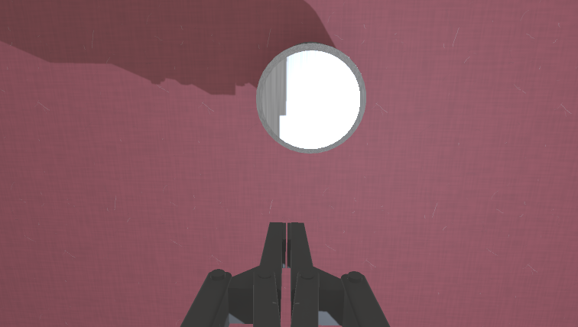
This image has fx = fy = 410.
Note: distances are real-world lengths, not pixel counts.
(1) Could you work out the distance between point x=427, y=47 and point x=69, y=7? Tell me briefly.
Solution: Point x=427, y=47 and point x=69, y=7 are 307 millimeters apart.
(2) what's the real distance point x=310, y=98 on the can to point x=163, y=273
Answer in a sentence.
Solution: The Euclidean distance from point x=310, y=98 on the can to point x=163, y=273 measures 277 millimeters.
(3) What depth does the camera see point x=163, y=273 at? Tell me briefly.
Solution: In camera coordinates, point x=163, y=273 has a depth of 423 millimeters.
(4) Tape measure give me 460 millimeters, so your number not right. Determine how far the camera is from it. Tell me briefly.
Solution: Along the camera's viewing axis, point x=163, y=273 is 460 millimeters out.
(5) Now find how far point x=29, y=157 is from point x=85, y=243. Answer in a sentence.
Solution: Measured point to point, point x=85, y=243 and point x=29, y=157 are 109 millimeters apart.
